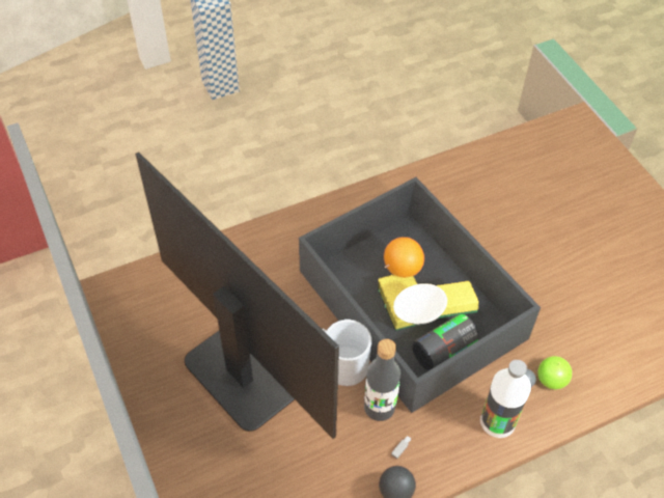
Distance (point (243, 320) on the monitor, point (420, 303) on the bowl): 0.4 m
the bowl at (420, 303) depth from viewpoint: 1.76 m
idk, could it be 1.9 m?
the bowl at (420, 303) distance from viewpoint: 1.76 m
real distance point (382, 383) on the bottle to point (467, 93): 2.02 m
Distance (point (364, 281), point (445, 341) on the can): 0.25 m
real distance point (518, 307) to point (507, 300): 0.03 m
